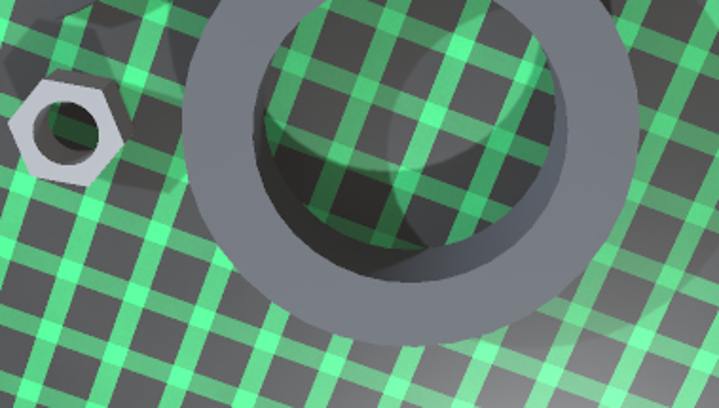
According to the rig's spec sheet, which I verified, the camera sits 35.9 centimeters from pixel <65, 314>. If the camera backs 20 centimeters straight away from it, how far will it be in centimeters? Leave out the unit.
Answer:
55.9
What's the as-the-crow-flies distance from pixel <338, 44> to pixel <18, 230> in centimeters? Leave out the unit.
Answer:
10.9
